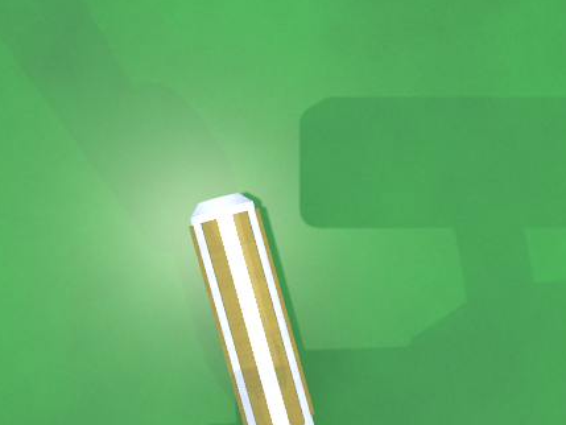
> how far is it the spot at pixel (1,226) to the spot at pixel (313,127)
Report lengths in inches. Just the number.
3.5
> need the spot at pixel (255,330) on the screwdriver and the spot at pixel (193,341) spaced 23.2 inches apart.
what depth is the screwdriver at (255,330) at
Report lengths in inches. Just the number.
6.5
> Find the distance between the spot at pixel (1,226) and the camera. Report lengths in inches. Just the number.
7.2
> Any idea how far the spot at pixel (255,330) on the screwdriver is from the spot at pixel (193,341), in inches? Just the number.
1
